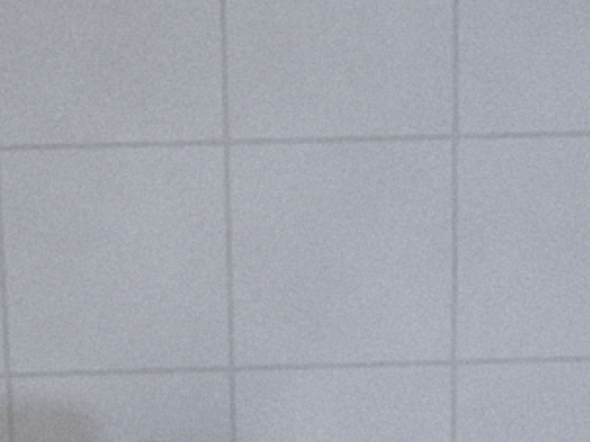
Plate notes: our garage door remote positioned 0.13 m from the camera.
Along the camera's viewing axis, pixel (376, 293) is 0.167 m out.
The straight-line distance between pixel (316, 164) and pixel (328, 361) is 0.036 m.
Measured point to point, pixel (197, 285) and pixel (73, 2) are 0.054 m apart.
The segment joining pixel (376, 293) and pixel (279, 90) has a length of 0.04 m.
